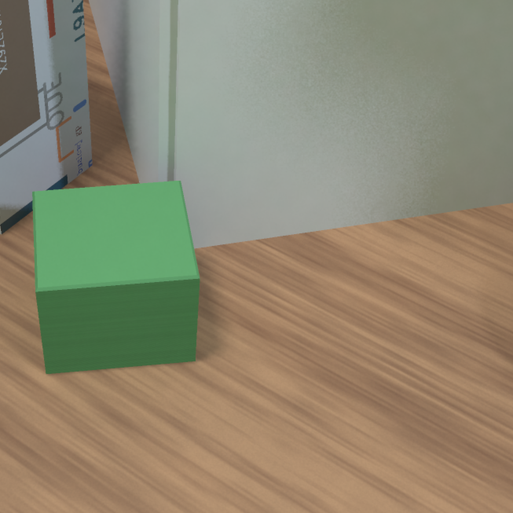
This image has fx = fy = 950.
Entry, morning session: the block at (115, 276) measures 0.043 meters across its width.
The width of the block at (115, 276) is 0.043 meters.
